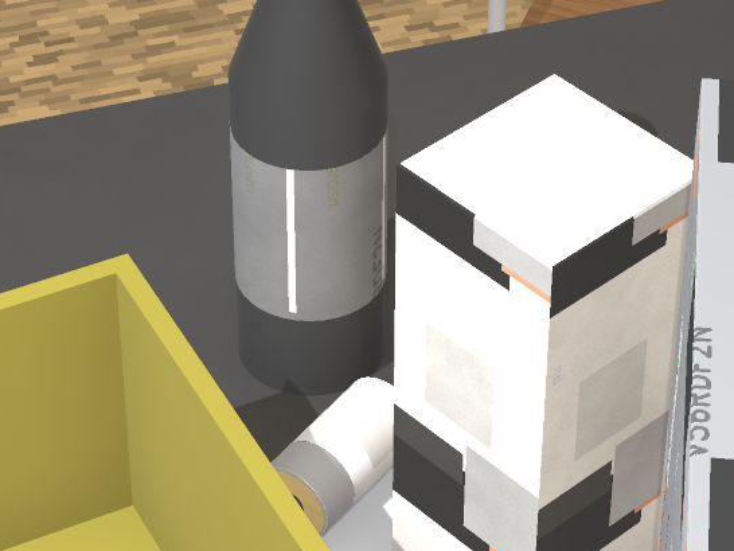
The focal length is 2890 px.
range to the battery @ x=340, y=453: 1.08 m
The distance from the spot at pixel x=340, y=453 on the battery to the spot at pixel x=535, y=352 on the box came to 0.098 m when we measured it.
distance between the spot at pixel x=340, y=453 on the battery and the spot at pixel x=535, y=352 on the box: 0.098 m
